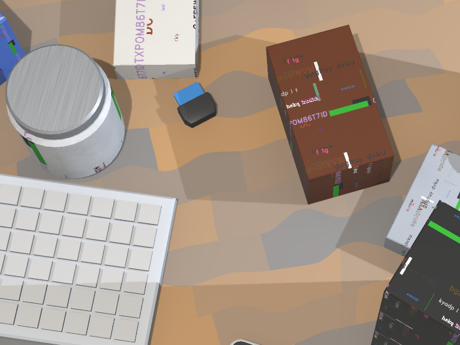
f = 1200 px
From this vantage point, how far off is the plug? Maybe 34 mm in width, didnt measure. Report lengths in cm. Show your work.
Actual size ≈ 3.0 cm
Edge pixels: (179, 113), (210, 96)
Size in the image = √((210 − 179)² + (113 − 96)²) = 35 px
Distance = focal length × actual size / size in the image = 1200 × 3.0 / 35 = 102.9 cm
